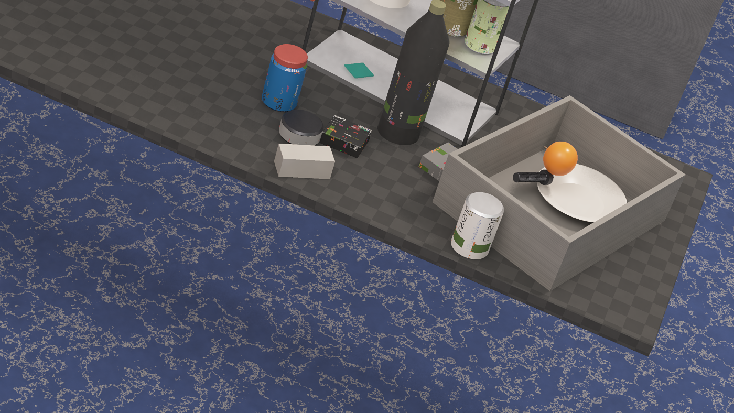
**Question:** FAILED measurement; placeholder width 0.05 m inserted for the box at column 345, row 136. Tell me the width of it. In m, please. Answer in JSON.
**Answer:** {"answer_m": 0.09}

